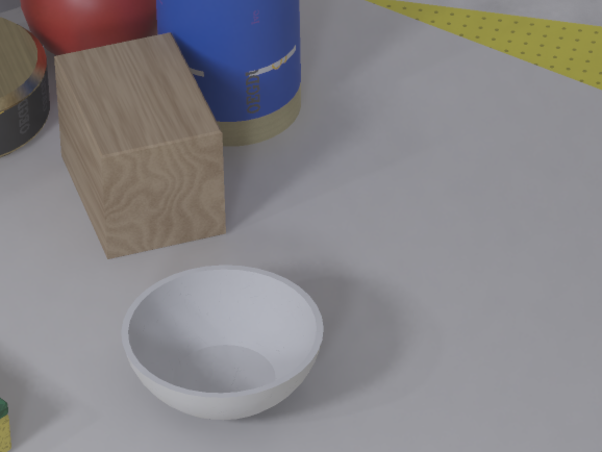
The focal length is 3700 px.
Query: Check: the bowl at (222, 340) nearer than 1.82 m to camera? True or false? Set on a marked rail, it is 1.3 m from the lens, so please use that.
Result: true
